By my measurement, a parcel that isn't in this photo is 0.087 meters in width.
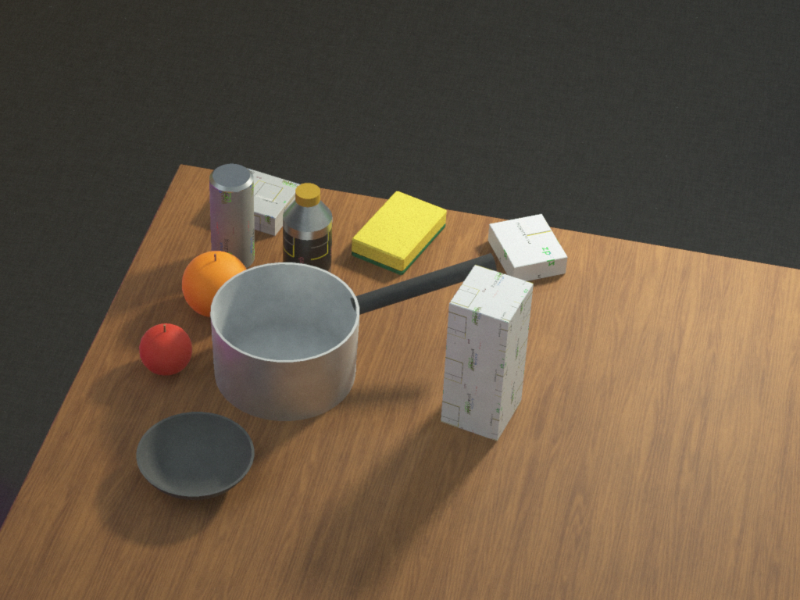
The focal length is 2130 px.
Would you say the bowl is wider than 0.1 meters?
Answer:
Yes.
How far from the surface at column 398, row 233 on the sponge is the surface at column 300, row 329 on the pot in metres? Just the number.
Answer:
0.2
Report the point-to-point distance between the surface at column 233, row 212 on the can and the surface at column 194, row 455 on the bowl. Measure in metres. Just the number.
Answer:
0.33
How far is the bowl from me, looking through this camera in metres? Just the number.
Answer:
2.38
